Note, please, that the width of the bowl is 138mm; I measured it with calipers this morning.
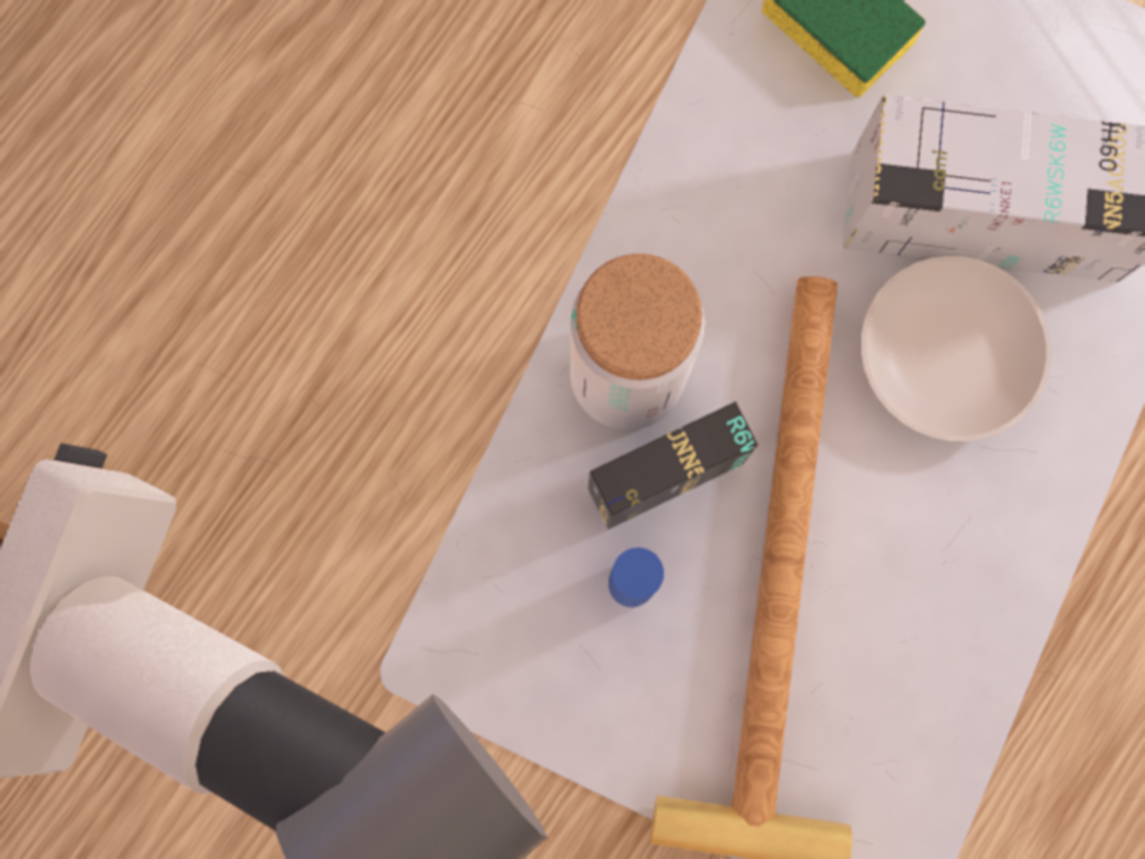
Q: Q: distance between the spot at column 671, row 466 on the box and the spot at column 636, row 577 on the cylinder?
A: 81mm
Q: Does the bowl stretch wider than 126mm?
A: yep
